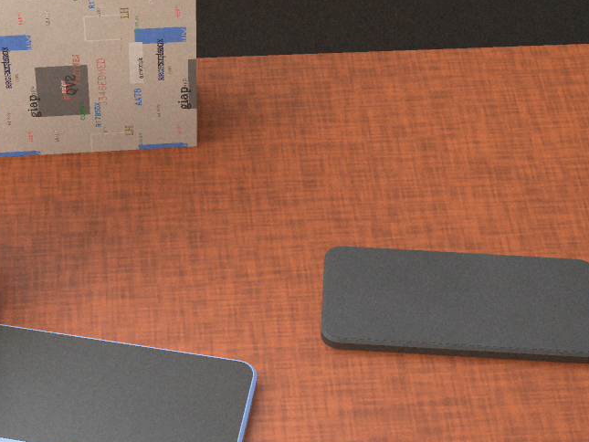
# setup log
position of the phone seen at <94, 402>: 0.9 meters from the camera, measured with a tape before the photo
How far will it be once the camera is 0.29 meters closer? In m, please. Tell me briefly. Going by the figure you gave, it's 0.61 meters.
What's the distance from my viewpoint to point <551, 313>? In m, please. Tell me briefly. 0.95 meters.
